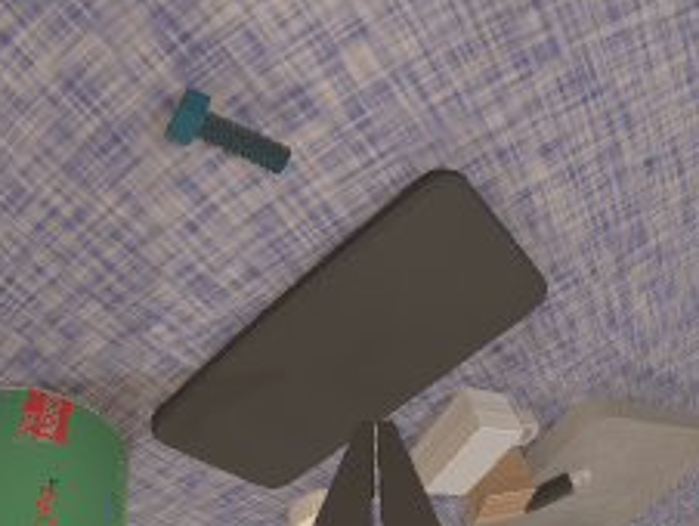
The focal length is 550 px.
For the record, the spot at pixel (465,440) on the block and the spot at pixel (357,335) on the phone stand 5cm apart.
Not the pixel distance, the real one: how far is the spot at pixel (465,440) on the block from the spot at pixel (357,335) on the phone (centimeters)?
5cm.
